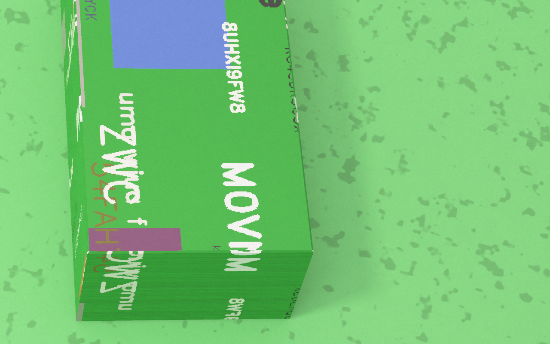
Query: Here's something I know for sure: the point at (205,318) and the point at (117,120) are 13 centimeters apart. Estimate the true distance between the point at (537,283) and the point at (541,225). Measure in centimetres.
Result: around 4.2 centimeters
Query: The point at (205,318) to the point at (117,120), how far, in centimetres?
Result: 13 centimeters
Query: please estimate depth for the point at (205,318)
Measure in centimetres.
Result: around 123 centimeters
